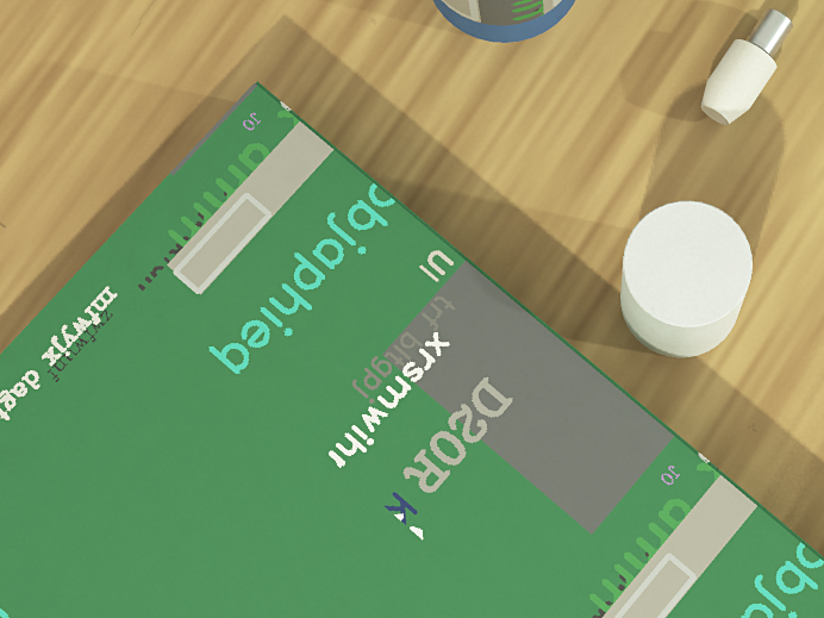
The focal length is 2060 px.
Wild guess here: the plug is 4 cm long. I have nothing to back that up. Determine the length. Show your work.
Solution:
Distance: about 56.5 cm
Opposite edges: (712, 118), (783, 12)
Size in the image = sqrt((783 - 712)^2 + (118 - 12)^2) = 128 px
Real size = distance * size in the image / focal length = 56.5 * 128 / 2060 = 3.5 cm
